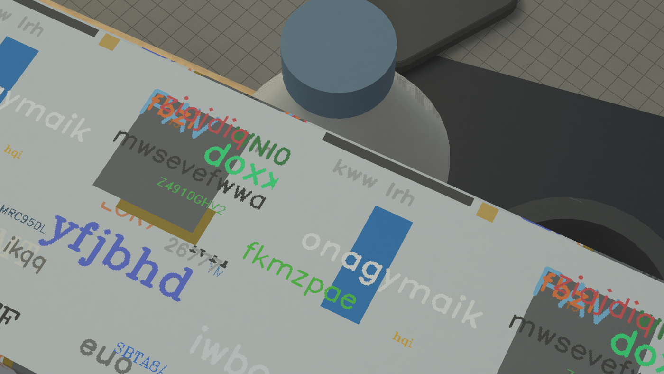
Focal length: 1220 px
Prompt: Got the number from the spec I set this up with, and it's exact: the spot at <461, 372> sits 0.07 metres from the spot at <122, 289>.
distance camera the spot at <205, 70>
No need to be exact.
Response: The camera is 0.68 metres from the spot at <205, 70>.

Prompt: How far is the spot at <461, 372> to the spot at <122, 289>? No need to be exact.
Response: I get 0.07 metres.

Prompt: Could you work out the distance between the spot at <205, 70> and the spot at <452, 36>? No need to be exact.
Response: It comes to 0.15 metres.

